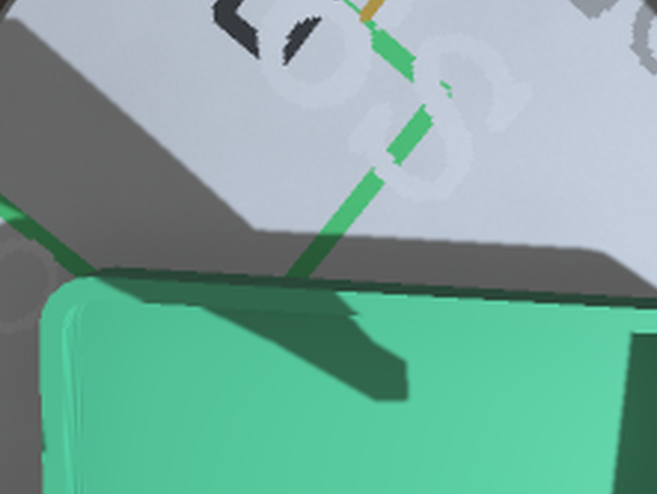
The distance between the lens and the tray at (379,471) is 173 mm.
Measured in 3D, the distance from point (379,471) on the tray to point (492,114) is 69 mm.
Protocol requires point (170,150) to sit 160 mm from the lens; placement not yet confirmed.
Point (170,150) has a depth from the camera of 173 mm.
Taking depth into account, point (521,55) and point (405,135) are 24 mm apart.
